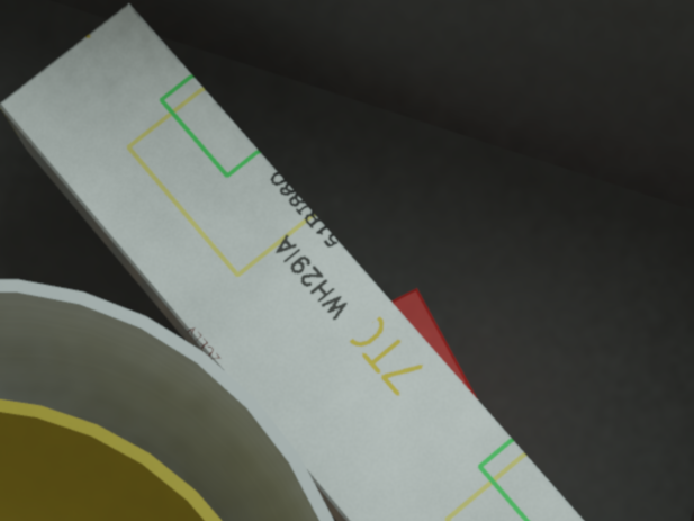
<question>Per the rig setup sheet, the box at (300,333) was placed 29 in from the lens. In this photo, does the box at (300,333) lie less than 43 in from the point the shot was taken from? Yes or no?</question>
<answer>yes</answer>
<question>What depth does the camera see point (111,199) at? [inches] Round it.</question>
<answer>roughly 30 in</answer>
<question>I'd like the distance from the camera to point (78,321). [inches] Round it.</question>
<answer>roughly 26 in</answer>
